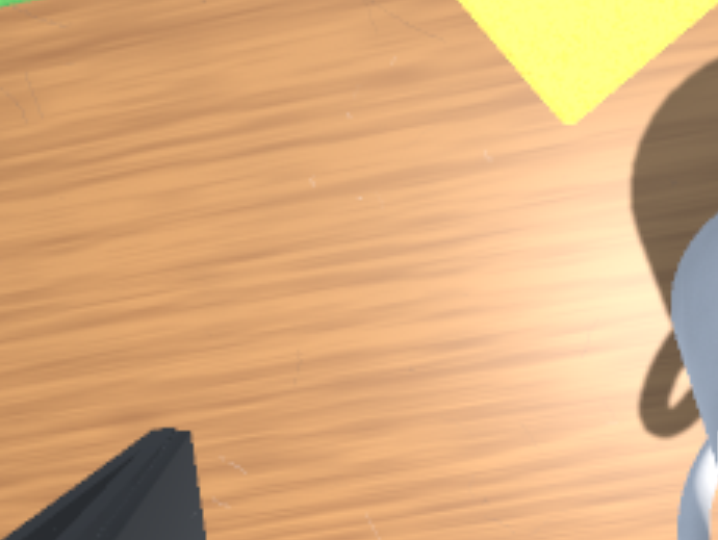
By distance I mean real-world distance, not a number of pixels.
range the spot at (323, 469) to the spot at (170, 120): 13.4 cm.
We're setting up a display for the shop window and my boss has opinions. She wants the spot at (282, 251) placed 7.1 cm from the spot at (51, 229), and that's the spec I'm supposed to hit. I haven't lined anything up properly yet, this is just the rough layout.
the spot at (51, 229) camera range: 31.9 cm.
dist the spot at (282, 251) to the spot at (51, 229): 7.7 cm.
